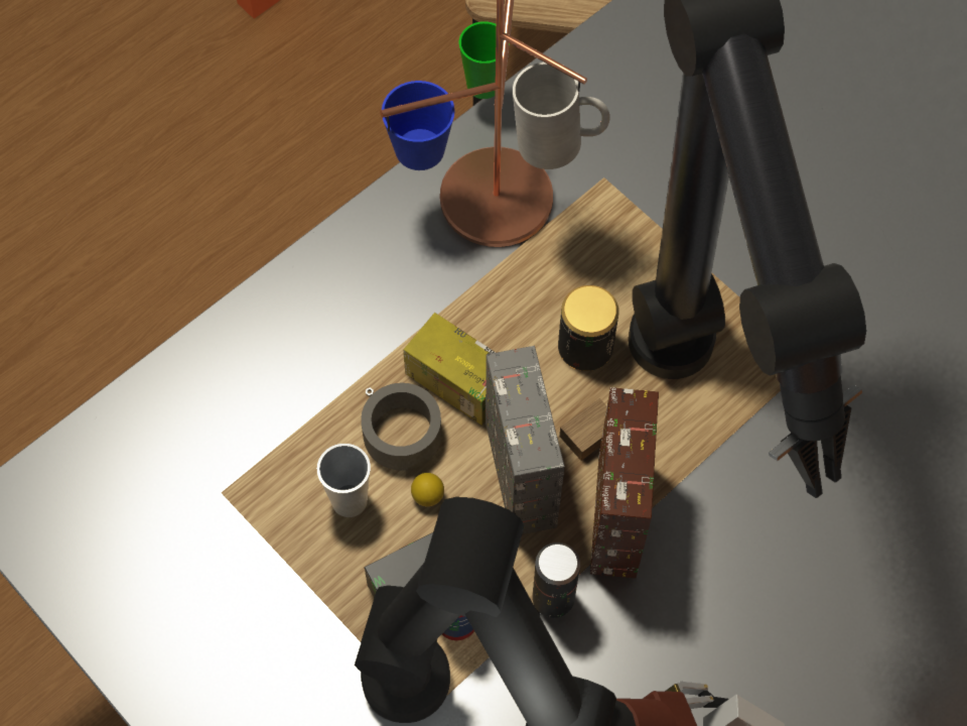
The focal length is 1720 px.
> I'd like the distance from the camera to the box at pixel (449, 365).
221 cm.
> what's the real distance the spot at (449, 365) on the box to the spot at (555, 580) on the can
34 cm.
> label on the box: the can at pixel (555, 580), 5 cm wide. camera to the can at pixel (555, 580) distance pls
194 cm.
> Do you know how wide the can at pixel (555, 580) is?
5 cm.
